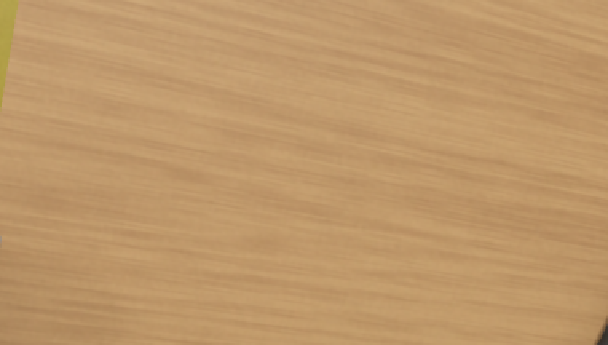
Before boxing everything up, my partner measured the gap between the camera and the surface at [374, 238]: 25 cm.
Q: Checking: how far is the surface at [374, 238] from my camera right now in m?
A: 0.25 m
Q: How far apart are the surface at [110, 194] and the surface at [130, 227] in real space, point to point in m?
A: around 0.01 m
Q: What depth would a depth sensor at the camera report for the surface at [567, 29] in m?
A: around 0.268 m
